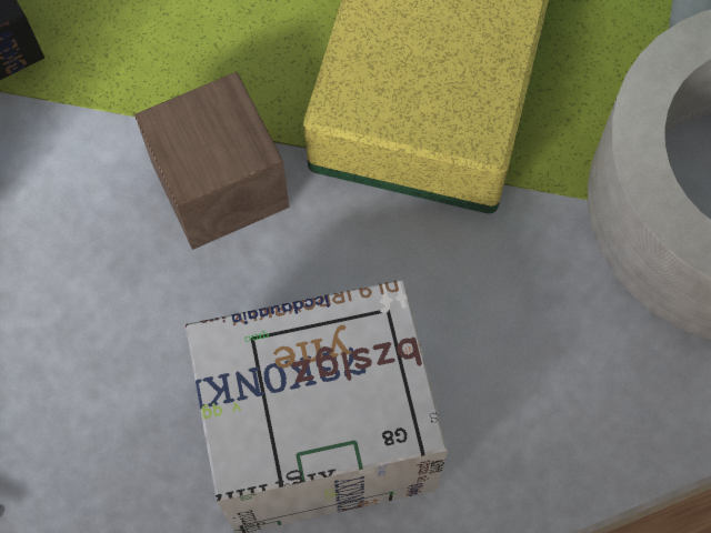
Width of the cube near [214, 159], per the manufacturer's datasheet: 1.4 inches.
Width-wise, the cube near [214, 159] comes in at 1.4 inches.
